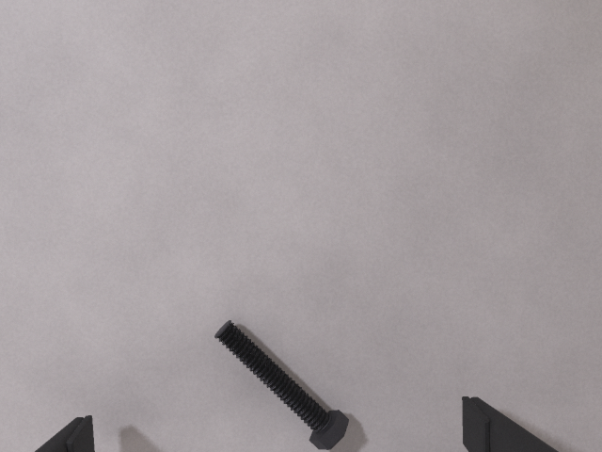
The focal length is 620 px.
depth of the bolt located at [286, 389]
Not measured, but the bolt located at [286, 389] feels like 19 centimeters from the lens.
15.1 centimeters.
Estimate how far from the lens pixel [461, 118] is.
15.8 centimeters.
